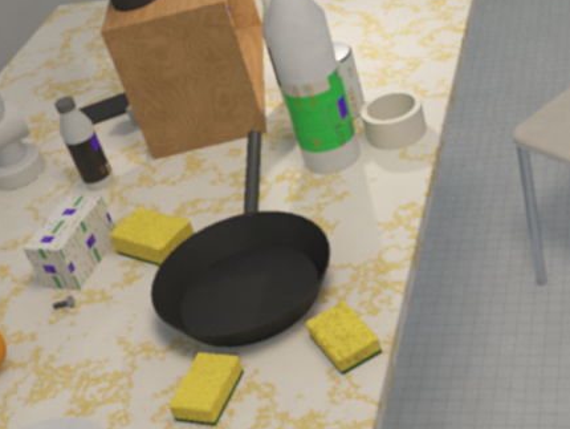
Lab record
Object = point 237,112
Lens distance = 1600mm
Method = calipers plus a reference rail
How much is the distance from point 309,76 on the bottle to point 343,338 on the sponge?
Straight line: 401mm.
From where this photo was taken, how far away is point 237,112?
1600mm, as you mentioned.
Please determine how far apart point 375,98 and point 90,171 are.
It comes to 457mm.
